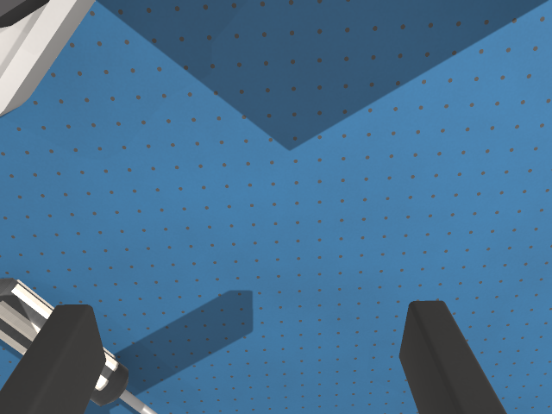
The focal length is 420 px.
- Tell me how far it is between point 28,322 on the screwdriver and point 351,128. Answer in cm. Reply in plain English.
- 13.6 centimeters
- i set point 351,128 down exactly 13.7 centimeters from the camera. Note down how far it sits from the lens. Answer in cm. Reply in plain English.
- Depth: 13.7 centimeters.
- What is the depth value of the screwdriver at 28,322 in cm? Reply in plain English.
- It's 15.5 centimeters away.
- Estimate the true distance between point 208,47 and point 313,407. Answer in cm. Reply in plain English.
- 17 centimeters
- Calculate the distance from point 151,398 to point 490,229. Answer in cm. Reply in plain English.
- I get 16.8 centimeters.
